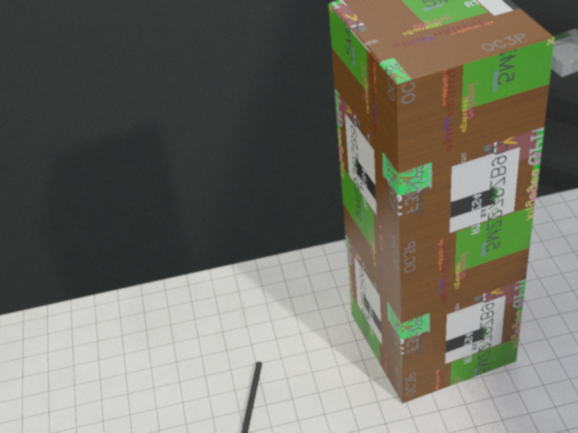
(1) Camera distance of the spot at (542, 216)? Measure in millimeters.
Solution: That's 571 mm.
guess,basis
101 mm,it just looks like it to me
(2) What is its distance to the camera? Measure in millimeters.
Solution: The spot at (542, 216) sits about 571 mm away.
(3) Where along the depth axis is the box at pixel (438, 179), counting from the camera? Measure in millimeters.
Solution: It's 380 mm away.
